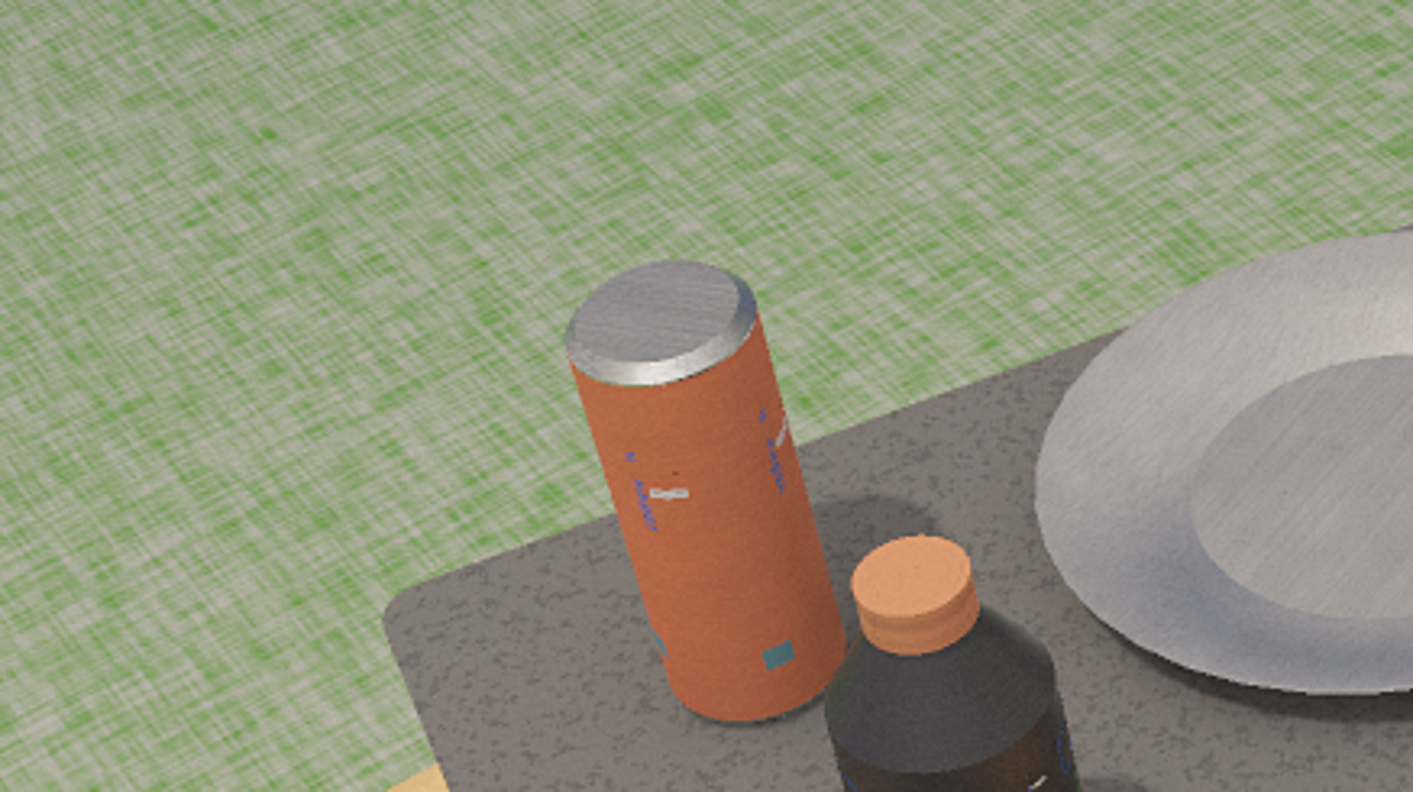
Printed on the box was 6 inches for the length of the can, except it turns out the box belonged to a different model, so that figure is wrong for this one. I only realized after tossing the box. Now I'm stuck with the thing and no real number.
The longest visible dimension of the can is 5 inches.
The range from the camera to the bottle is 40 inches.
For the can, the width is 2 inches.
